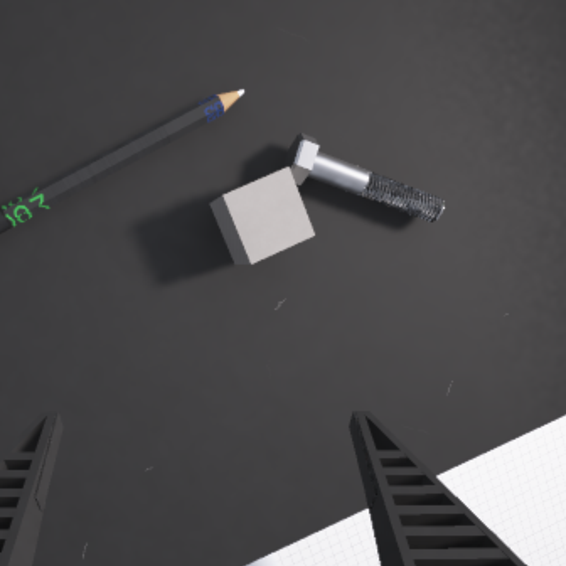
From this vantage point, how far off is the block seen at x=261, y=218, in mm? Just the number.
218
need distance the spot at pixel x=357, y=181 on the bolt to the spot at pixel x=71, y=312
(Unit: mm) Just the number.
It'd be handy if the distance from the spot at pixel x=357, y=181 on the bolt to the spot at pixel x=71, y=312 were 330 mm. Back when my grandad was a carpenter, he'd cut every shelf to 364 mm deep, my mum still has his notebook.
140
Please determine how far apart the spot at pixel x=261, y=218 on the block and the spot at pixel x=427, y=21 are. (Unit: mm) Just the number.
132
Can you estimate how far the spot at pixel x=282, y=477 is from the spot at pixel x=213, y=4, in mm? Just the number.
220
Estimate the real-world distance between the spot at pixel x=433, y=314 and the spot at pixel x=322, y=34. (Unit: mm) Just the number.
143
